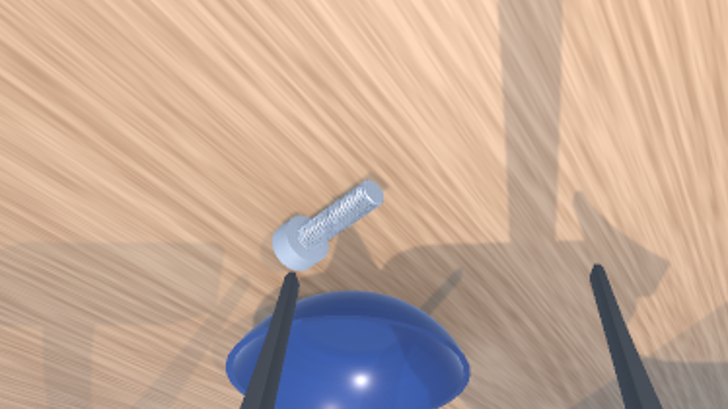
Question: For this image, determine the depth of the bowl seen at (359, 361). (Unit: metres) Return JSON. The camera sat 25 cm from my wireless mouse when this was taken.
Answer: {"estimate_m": 0.257}

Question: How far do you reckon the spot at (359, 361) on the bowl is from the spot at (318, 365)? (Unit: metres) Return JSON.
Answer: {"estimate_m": 0.021}

